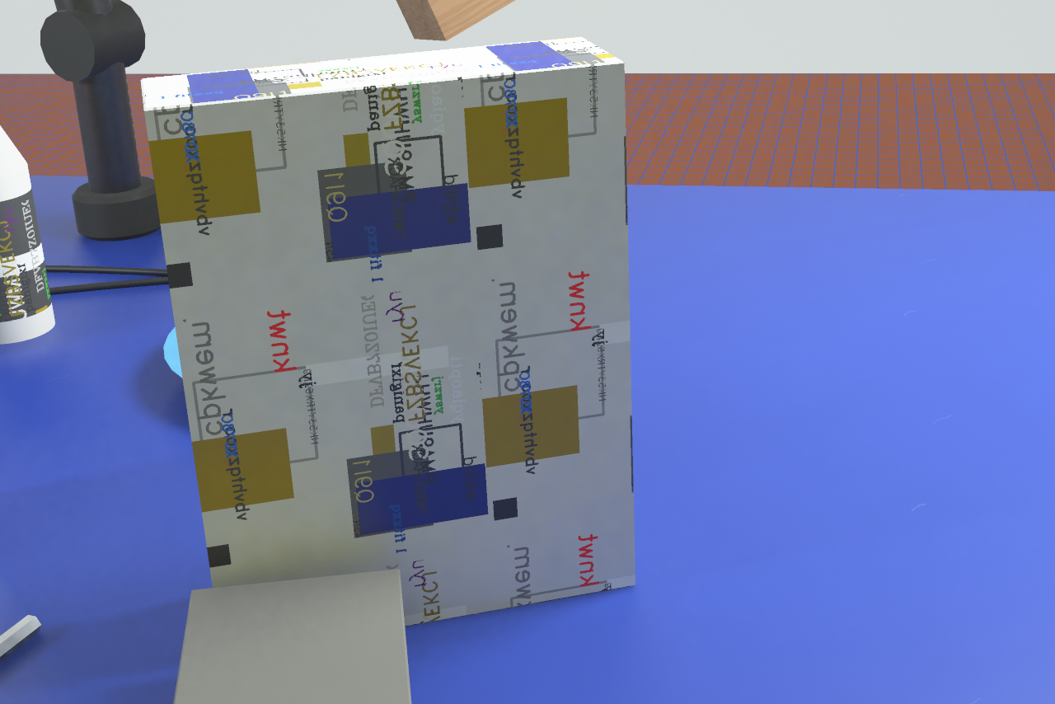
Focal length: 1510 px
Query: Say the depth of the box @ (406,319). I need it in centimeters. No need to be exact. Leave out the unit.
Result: 59
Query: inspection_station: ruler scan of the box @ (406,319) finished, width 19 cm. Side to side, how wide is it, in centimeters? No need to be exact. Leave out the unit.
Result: 19
